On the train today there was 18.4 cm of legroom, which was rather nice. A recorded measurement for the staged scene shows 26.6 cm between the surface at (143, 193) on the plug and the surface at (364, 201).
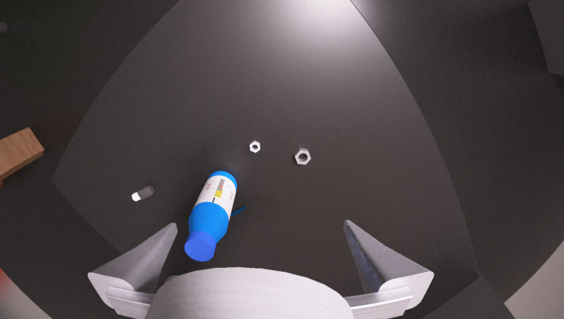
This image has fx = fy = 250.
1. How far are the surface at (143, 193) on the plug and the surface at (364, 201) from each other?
26.6 cm
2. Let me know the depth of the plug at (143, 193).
approx. 26.3 cm
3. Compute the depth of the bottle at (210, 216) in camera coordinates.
approx. 19.2 cm
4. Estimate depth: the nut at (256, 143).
approx. 25.2 cm
